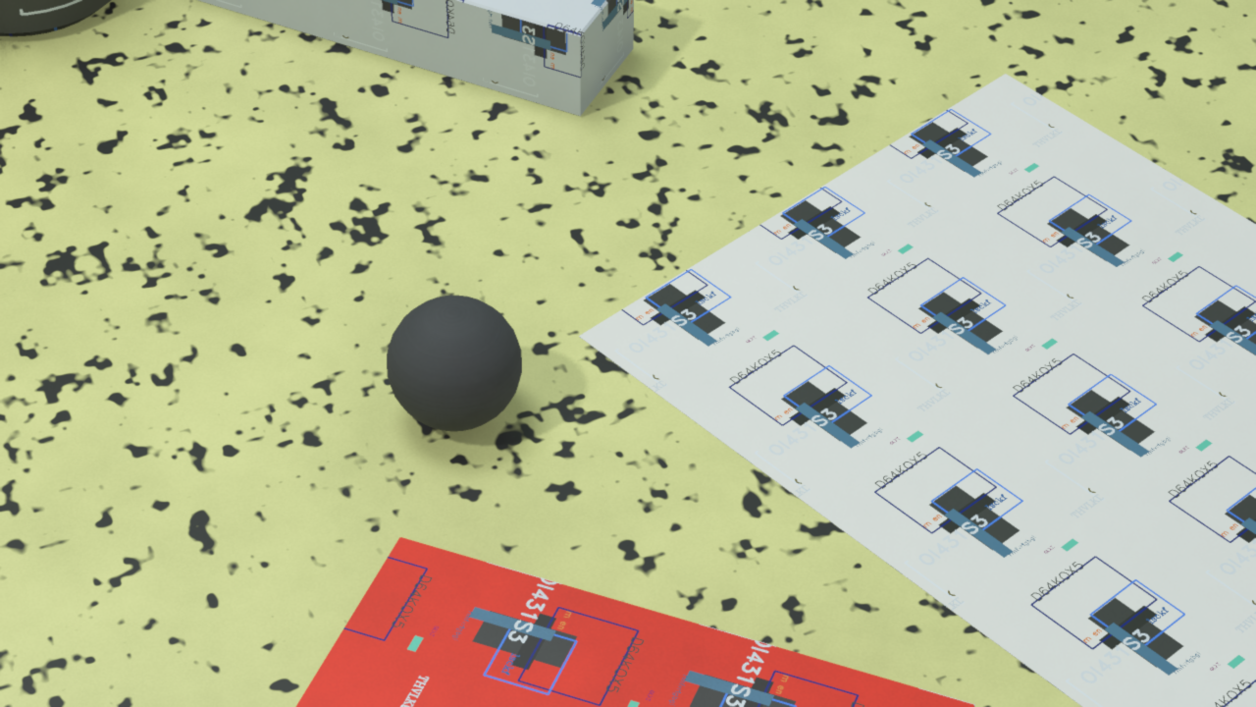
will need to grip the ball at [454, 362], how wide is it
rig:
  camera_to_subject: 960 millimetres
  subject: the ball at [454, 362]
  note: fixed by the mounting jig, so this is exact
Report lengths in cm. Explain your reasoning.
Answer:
Distance ≈ 96.0 cm (your figure)
Endpoints: (387, 363), (521, 363)
Apparent size = 521 − 387 = 134 px
Focal length ≈ 3080 px
Physical size = distance × apparent size / focal length = 96.0 × 134 / 3080 = 4.2 cm
